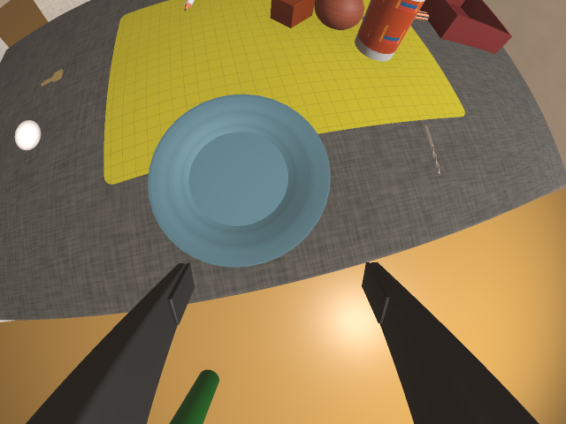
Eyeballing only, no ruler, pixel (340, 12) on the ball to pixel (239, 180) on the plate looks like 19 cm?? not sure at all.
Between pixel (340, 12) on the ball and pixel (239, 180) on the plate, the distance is 24.1 cm.
